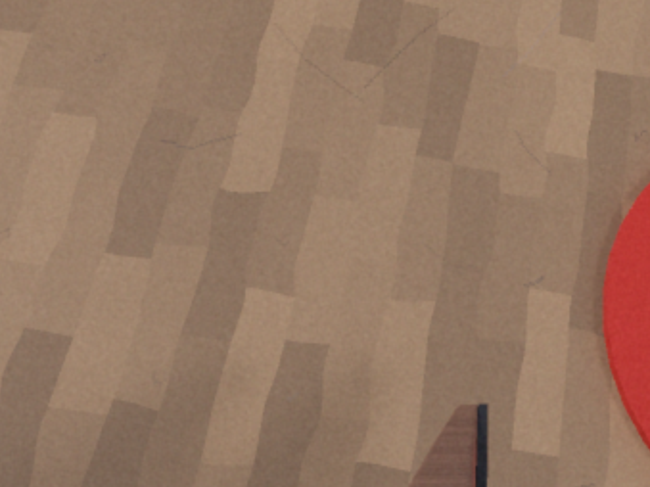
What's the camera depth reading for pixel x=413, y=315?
190 mm
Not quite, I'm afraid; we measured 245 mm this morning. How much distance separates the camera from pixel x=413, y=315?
245 mm
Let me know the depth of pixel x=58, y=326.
250 mm
